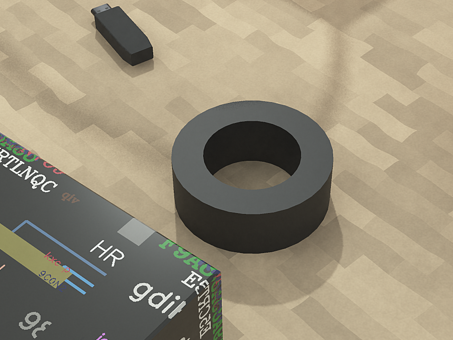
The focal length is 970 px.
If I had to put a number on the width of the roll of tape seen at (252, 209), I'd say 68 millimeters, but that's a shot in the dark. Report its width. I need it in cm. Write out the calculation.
Distance from the camera ≈ 31.0 cm
Endpoints: (172, 176), (331, 176)
Apparent size = 331 - 172 = 159 px
Real size = distance from the camera × apparent size / focal length = 31.0 × 159 / 970 = 5.1 cm
